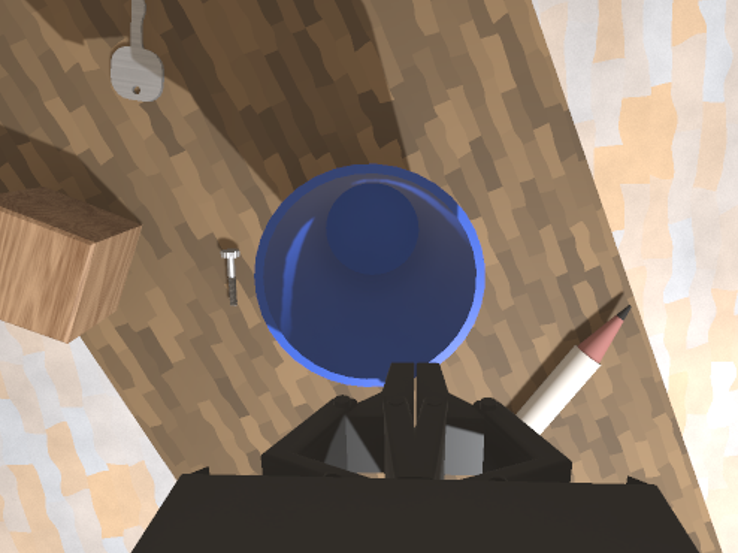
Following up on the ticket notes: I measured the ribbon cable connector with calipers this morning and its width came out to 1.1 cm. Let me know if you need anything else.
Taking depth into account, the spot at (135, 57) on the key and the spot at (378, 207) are 13.6 cm apart.
